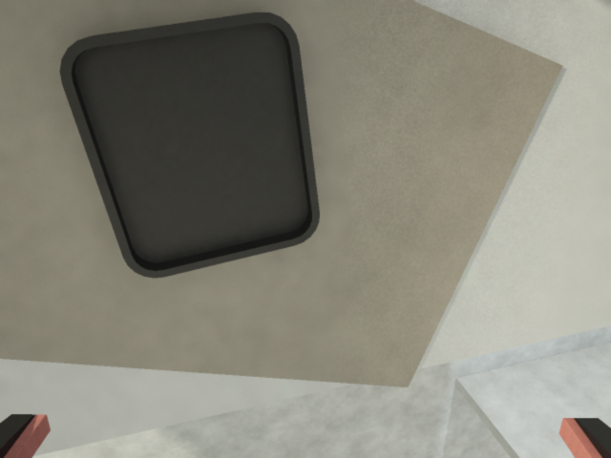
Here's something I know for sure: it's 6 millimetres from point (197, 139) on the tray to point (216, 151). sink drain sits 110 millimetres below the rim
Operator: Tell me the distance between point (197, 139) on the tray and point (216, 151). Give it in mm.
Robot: 6 millimetres.
